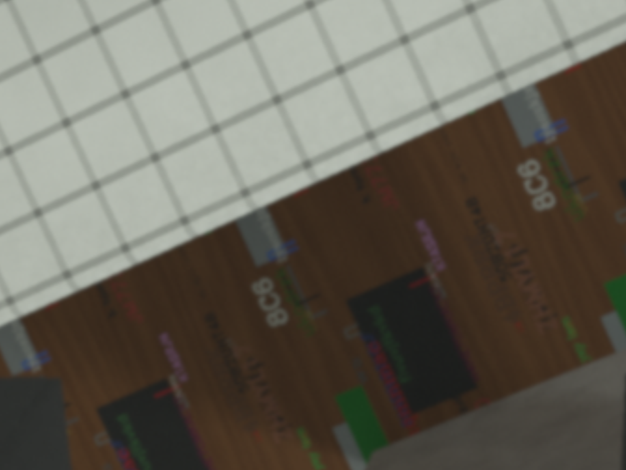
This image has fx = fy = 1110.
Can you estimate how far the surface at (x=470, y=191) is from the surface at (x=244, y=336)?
31 centimetres
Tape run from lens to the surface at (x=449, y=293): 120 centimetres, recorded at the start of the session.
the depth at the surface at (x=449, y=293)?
120 centimetres
